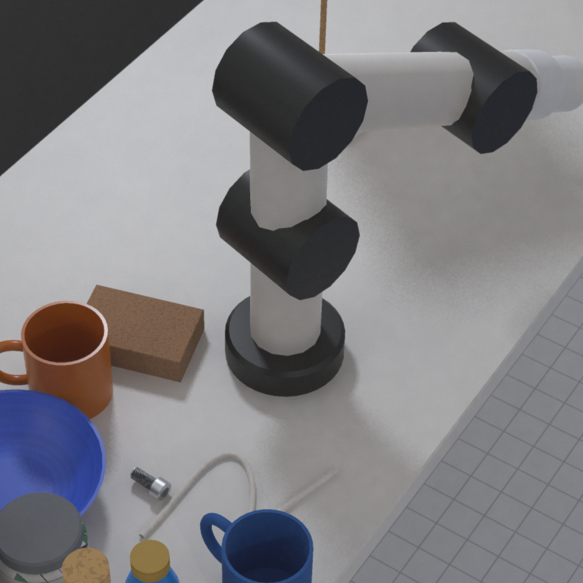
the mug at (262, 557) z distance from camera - 1.4 meters
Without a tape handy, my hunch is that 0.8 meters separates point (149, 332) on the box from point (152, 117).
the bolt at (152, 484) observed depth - 1.5 meters
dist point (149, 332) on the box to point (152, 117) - 0.3 meters
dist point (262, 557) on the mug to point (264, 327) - 0.2 meters
